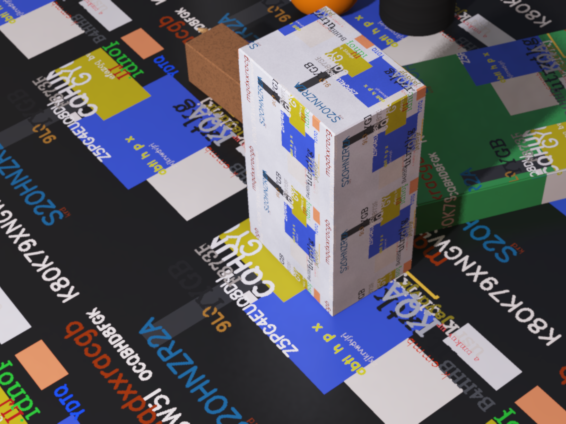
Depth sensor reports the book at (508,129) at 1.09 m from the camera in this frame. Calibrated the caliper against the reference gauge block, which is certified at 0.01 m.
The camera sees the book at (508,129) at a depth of 1.09 m.
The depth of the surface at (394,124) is 0.88 m.
